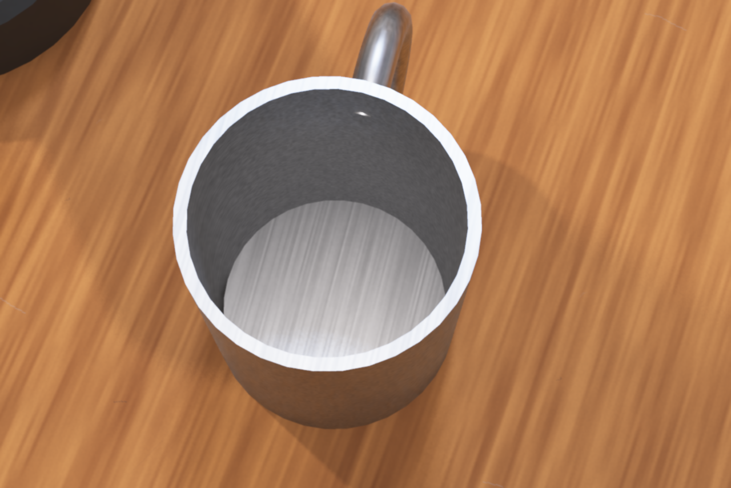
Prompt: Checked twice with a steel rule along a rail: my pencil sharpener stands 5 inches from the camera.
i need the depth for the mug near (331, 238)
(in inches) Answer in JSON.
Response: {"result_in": 15}

